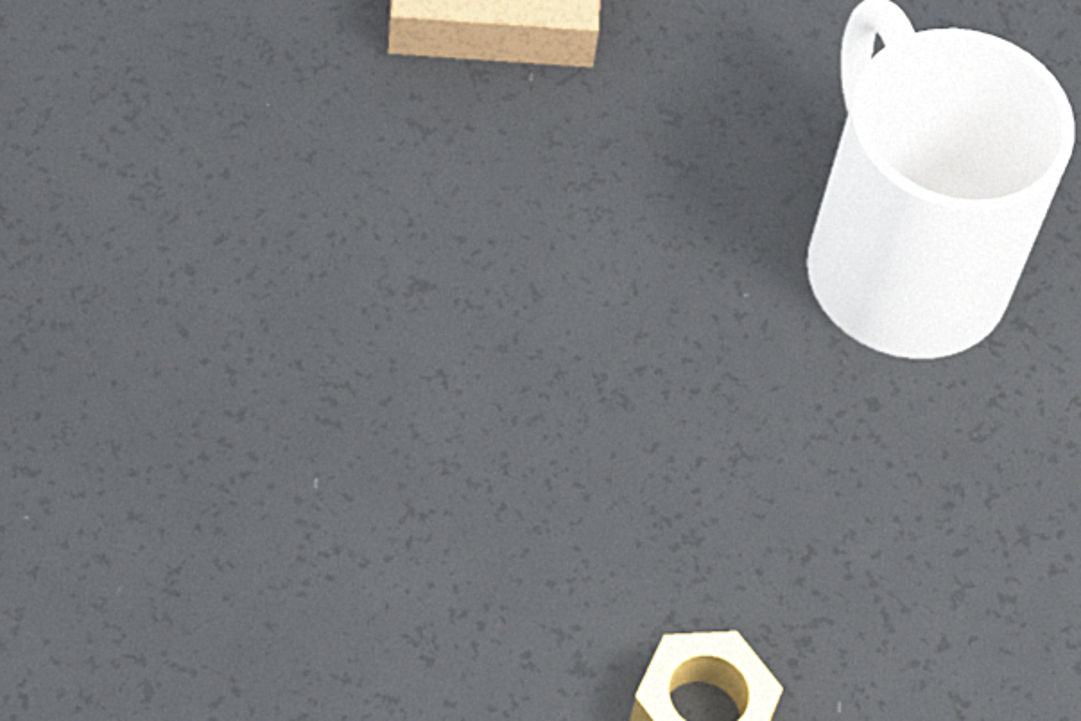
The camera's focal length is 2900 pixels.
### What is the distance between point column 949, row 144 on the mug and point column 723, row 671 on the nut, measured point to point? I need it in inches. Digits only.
8

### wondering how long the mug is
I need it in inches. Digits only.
4.3

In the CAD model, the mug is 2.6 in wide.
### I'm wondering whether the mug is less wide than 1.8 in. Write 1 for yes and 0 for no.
0

